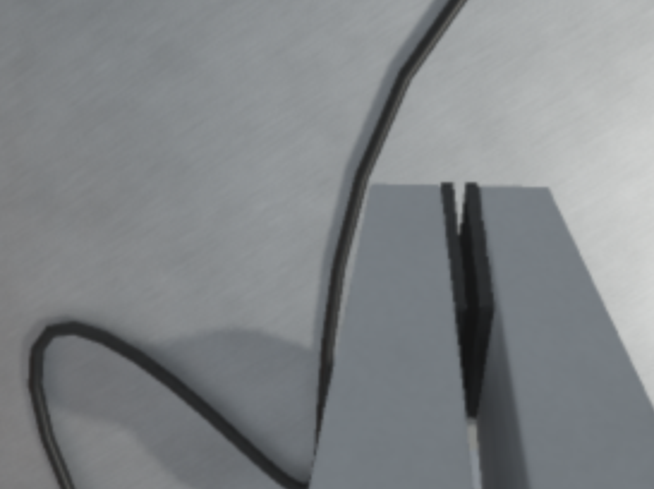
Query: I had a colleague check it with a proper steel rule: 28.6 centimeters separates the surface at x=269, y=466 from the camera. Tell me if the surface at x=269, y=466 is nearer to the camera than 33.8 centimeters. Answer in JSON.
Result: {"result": true}
